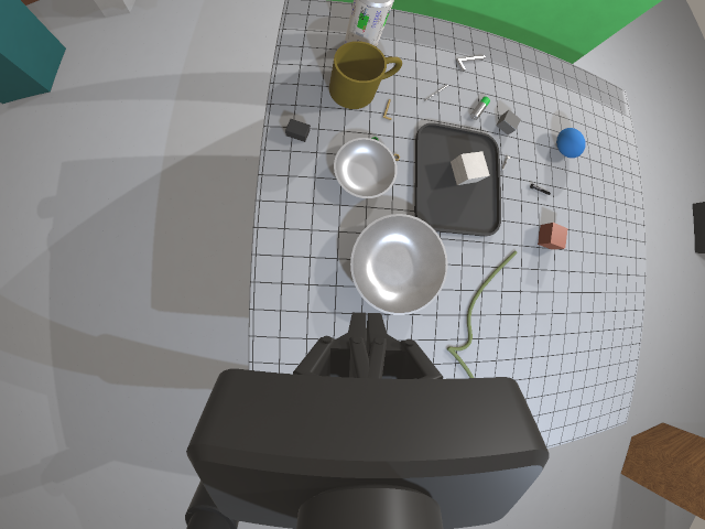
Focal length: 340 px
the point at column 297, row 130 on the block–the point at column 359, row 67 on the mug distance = 14.7 cm.
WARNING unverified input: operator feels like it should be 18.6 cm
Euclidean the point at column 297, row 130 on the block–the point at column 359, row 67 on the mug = 14.7 cm.
